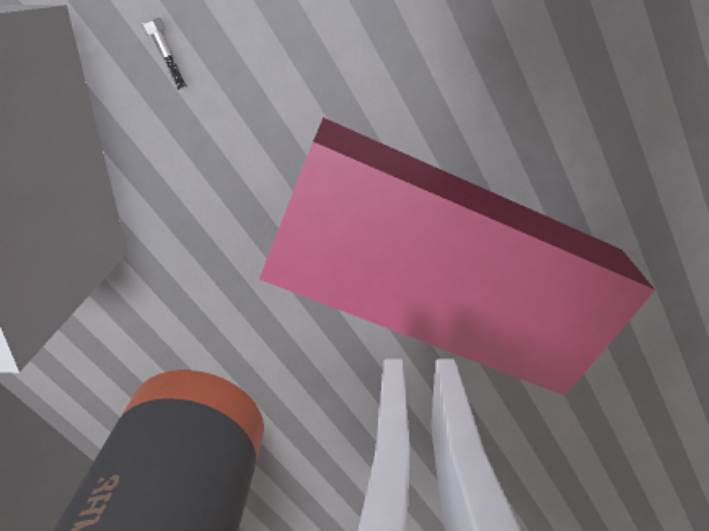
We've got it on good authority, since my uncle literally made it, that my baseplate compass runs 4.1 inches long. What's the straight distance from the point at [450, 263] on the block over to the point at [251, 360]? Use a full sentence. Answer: The Euclidean distance from the point at [450, 263] on the block to the point at [251, 360] measures 3.5 inches.
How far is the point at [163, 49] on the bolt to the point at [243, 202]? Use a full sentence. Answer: The segment joining the point at [163, 49] on the bolt and the point at [243, 202] has a length of 1.8 inches.
